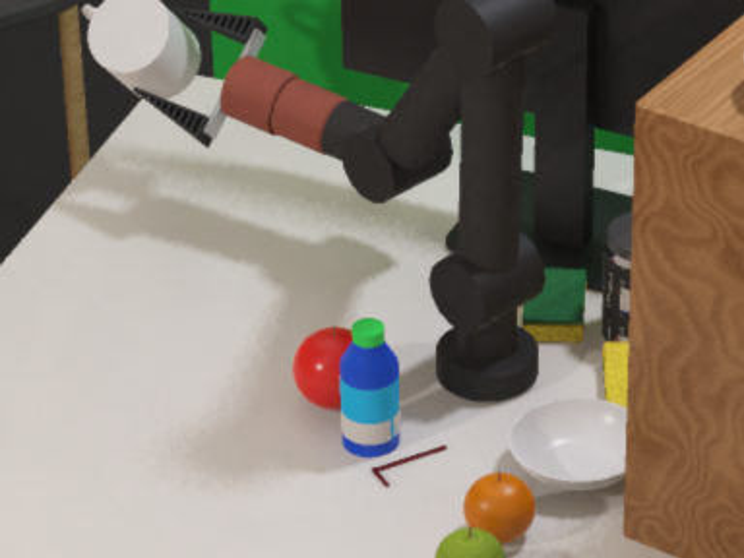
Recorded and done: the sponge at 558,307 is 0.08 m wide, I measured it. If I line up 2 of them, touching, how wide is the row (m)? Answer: 0.16 m
